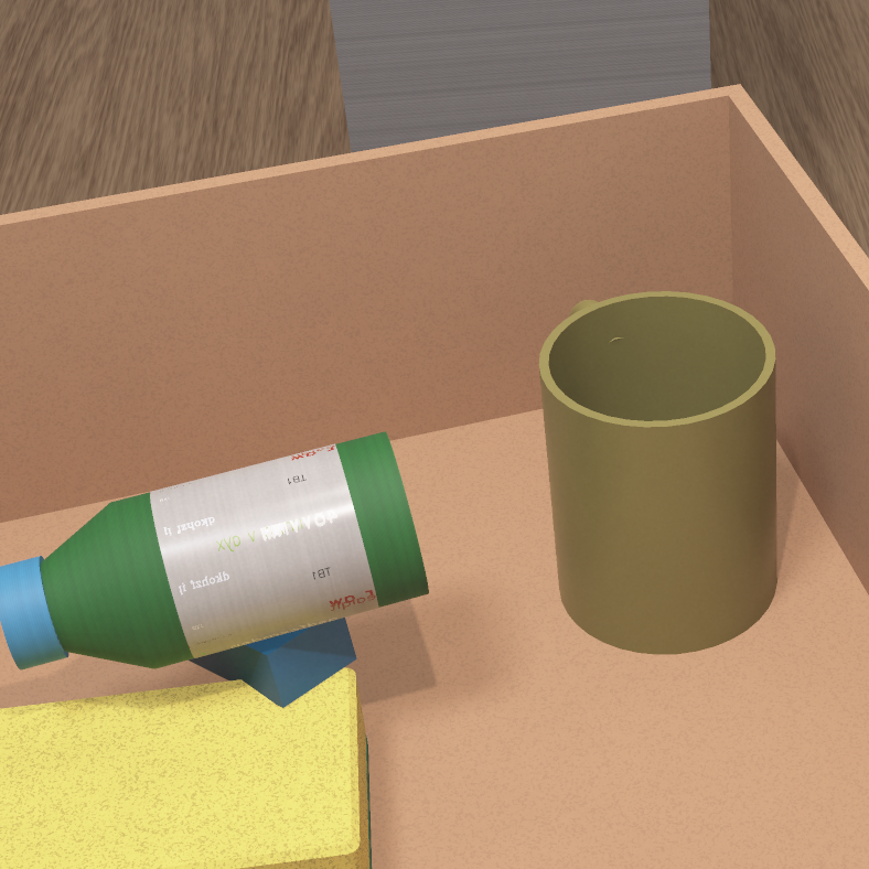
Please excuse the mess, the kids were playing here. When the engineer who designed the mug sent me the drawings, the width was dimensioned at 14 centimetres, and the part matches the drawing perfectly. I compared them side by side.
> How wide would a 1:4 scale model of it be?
That would be 3.5 centimetres.
